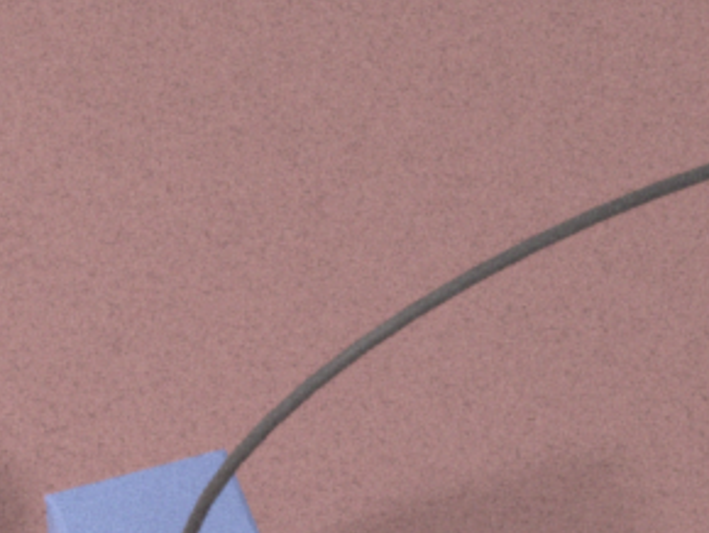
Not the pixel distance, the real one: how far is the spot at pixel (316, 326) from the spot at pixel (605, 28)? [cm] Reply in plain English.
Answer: A string stretched from the spot at pixel (316, 326) to the spot at pixel (605, 28) would measure 16 centimeters.
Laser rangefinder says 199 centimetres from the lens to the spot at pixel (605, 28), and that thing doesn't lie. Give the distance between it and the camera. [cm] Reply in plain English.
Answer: The z-distance from the camera to the spot at pixel (605, 28) is 199 centimeters.
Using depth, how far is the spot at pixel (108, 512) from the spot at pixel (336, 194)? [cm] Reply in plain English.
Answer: Measured point to point, the spot at pixel (108, 512) and the spot at pixel (336, 194) are 21 centimeters apart.
